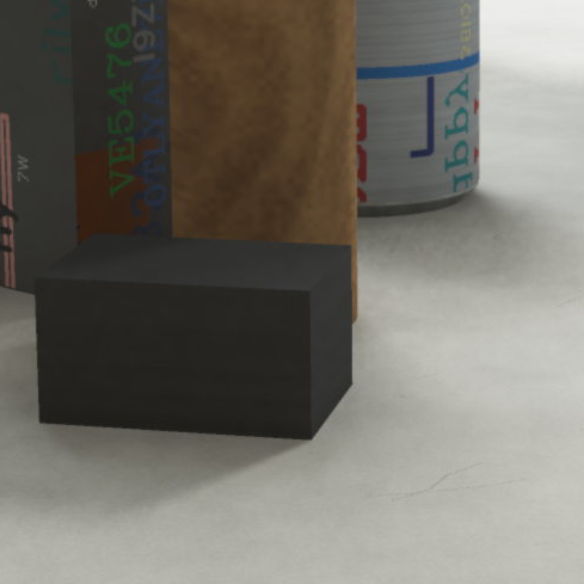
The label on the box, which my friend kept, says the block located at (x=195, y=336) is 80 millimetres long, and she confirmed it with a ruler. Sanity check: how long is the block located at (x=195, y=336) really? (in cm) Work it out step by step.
Physical size ≈ 8.0 cm (from the question)
Answer: 8.0 cm
